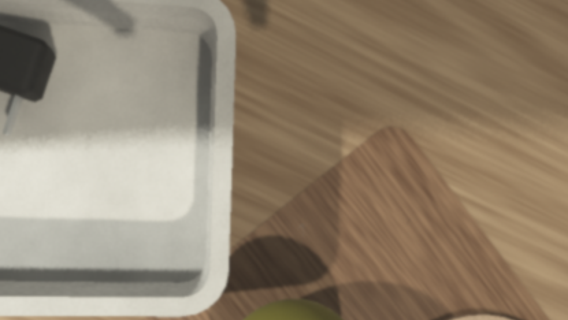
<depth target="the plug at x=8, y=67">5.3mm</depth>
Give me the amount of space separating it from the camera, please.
5.3mm can't be right. It looks like about 246mm.
